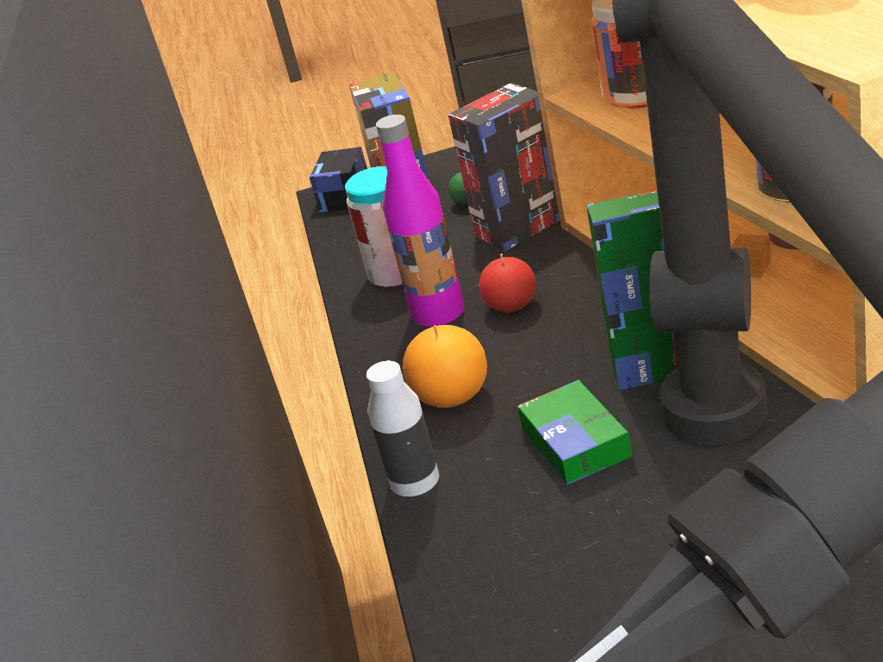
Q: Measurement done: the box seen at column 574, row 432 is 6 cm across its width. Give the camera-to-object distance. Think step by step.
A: Real span = 6.0 cm (given)
Edge pixels: (537, 447), (612, 414)
Apparent span = √((612 - 537)² + (447 - 414)²) = 82 px
Focal length ≈ 1240 px
Depth = focal length · real span / apparent span = 1240 · 6.0 / 82 = 90.7 cm
